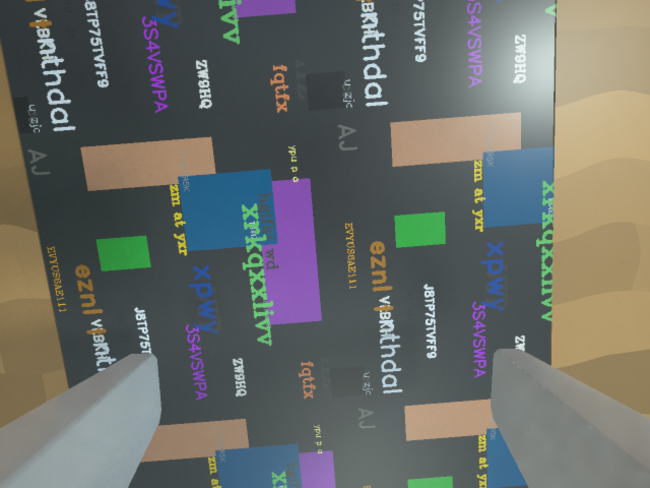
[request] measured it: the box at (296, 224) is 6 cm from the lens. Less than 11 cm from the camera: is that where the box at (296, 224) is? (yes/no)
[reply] yes
